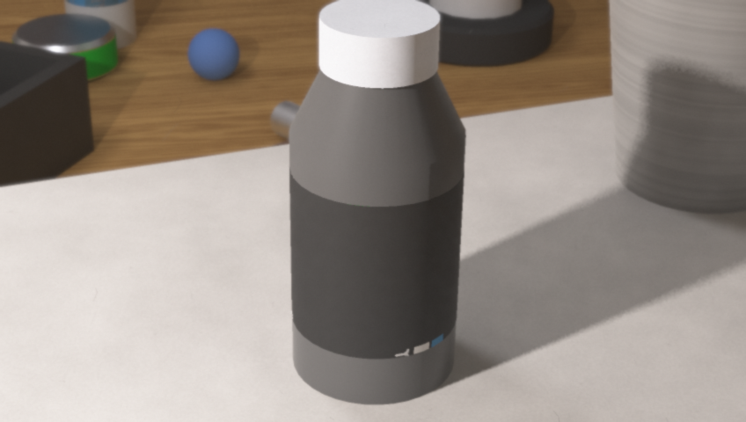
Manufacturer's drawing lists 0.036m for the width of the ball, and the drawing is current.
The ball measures 0.036m across.
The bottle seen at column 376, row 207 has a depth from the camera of 0.294m.
